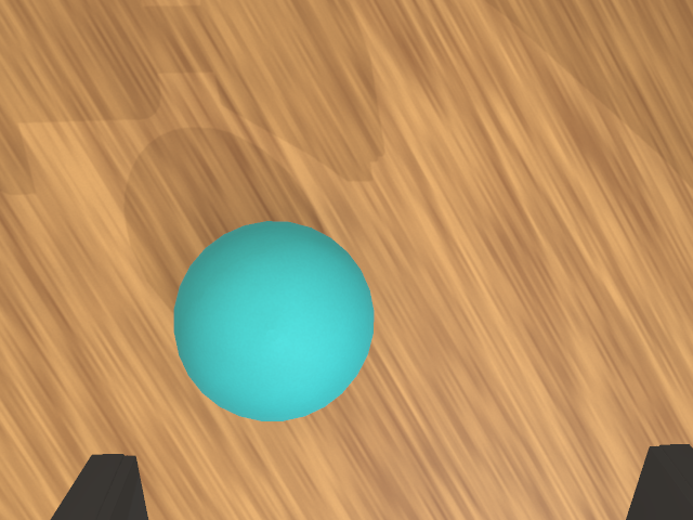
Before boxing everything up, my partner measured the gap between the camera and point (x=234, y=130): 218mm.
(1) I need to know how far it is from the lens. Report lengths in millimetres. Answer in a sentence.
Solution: It's 218mm away.
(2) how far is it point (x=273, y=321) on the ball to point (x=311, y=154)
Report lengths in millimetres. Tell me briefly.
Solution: 89mm
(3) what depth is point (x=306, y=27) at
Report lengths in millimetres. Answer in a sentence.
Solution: That's 219mm.
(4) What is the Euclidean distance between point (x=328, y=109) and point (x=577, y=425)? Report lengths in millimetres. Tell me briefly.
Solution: 168mm
